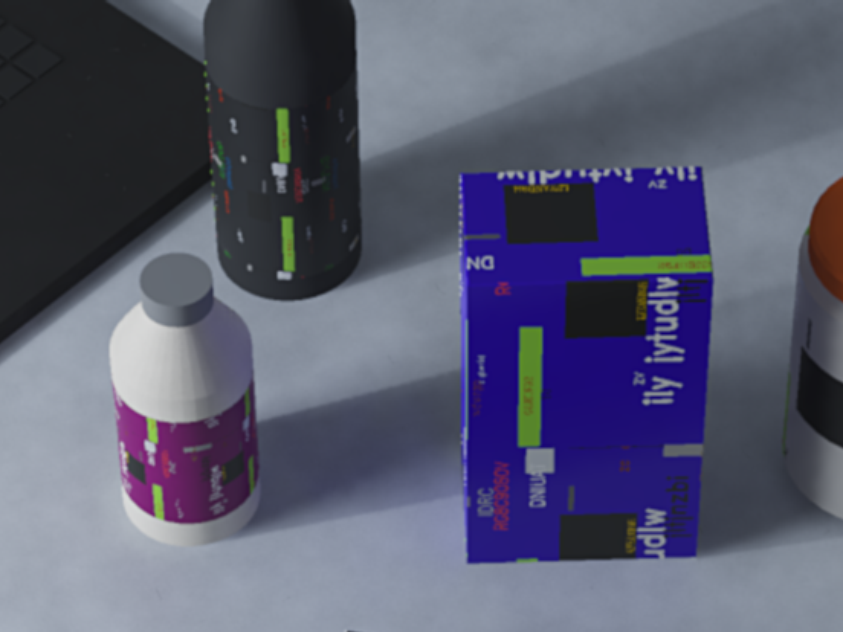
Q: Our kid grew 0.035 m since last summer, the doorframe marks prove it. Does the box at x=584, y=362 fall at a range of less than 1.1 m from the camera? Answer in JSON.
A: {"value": false}
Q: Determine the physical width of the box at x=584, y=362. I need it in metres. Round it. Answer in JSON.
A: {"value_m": 0.1}
